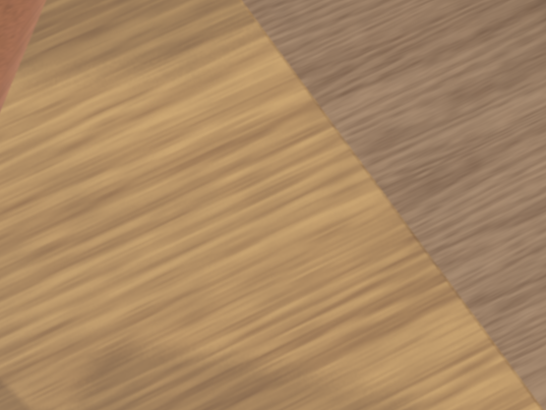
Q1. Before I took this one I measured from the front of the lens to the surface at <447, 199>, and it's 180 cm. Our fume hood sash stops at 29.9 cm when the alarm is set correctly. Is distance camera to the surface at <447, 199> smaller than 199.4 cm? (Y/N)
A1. Y

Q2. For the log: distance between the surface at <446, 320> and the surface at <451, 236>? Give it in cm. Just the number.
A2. 87.3

